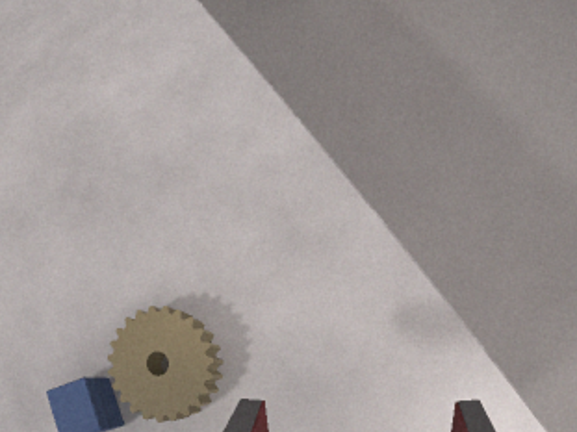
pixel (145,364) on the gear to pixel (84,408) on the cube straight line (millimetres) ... 42
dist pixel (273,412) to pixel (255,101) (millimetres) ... 192
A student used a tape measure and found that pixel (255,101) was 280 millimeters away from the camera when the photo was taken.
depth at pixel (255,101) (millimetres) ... 280
